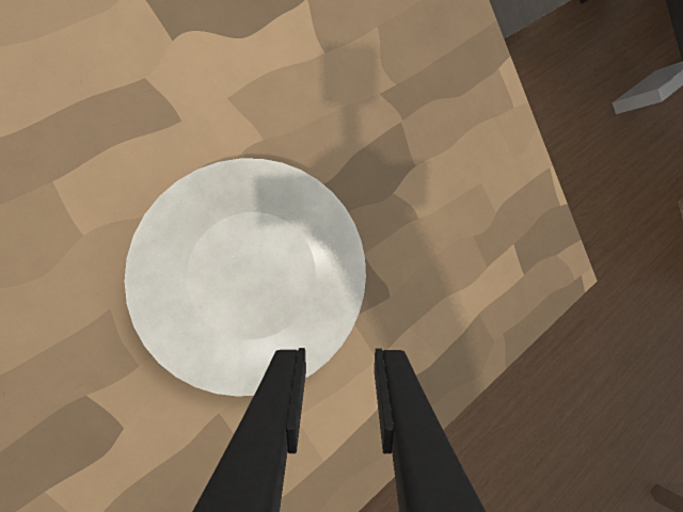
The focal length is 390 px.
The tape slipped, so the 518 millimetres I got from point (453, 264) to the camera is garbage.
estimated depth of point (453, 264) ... 424 millimetres
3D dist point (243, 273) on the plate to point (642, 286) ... 2407 millimetres
